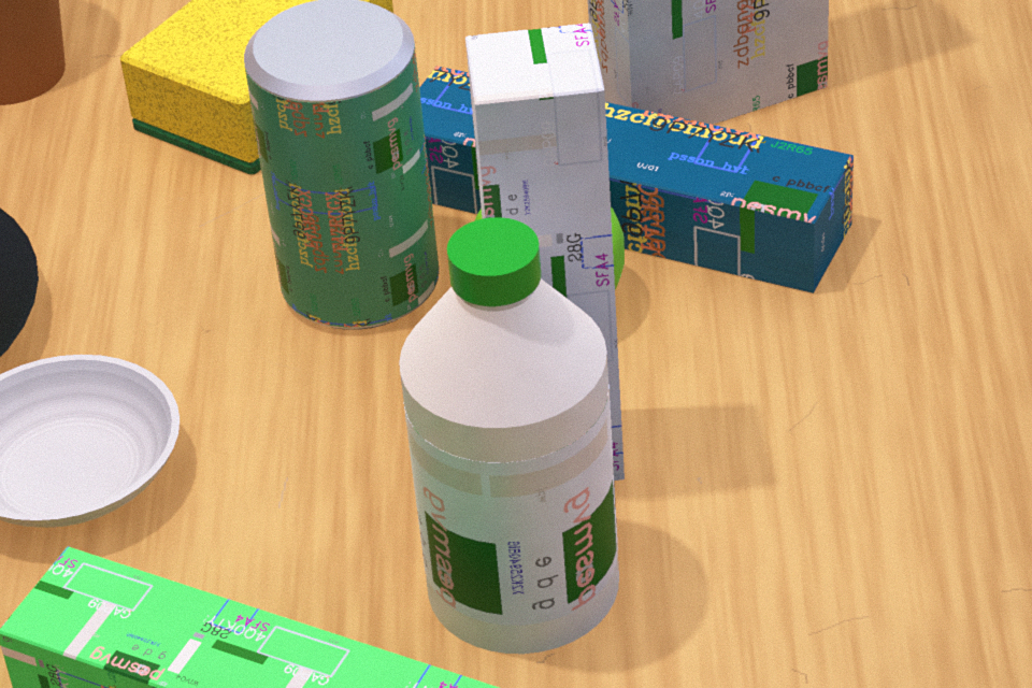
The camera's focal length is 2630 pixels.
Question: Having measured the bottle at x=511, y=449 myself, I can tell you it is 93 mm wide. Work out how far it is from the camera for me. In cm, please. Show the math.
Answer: Physical size = 9.3 cm (given)
Opposite edges: (409, 441), (610, 428)
Size in the image = sqrt((610 - 409)^2 + (441 - 428)^2) = 201 px
Distance = focal length * physical size / size in the image = 2630 * 9.3 / 201 = 121.7 cm
